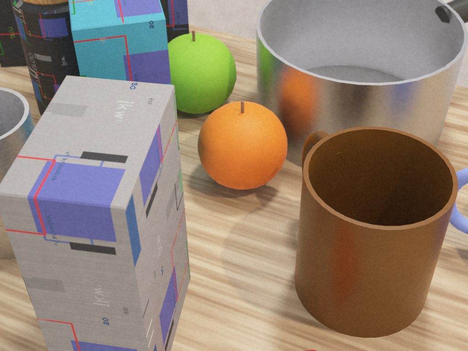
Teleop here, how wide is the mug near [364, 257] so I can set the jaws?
88 mm
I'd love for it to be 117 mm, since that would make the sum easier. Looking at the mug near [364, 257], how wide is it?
88 mm
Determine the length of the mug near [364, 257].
137 mm
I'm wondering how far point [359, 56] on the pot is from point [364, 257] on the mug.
319 mm
